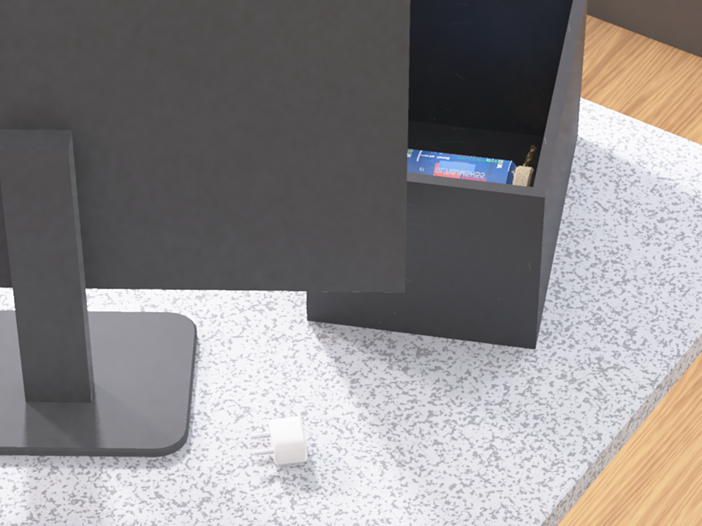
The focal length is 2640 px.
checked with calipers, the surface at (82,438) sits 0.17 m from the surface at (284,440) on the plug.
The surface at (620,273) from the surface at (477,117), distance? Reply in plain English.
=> A straight line from the surface at (620,273) to the surface at (477,117) would be 0.24 m long.
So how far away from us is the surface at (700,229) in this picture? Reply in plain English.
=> The distance between the lens and the surface at (700,229) is 2.41 m.
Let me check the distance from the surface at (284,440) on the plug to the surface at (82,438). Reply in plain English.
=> The distance from the surface at (284,440) on the plug to the surface at (82,438) is 0.17 m.
